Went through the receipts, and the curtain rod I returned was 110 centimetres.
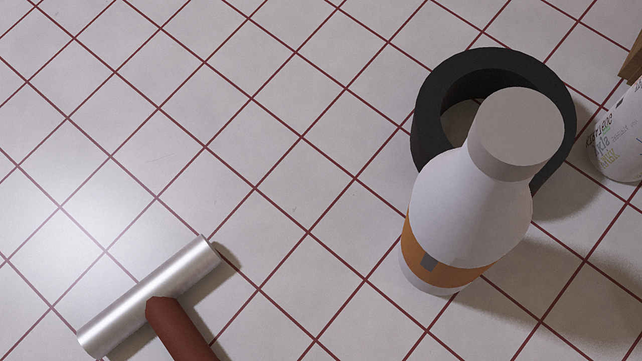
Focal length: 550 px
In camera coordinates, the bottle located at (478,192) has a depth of 22.1 centimetres.
